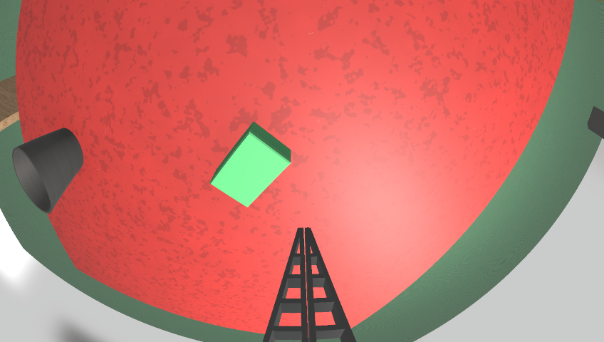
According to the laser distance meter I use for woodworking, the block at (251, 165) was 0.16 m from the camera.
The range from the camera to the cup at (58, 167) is 0.12 m.
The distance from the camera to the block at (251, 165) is 0.16 m.
